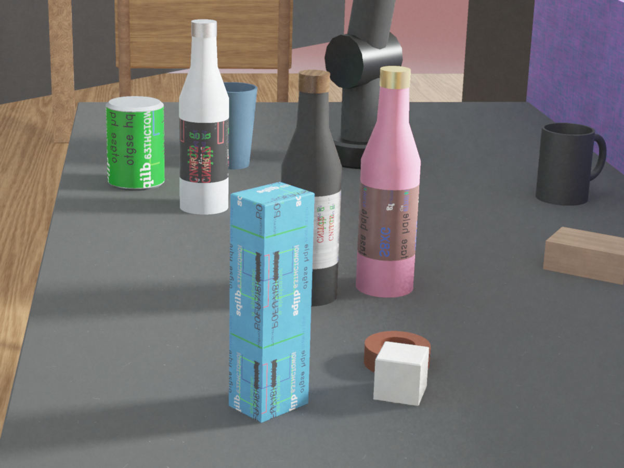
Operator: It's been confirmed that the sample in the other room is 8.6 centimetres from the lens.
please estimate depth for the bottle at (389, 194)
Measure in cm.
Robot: 122.5 centimetres
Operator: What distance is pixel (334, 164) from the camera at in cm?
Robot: 119.8 centimetres
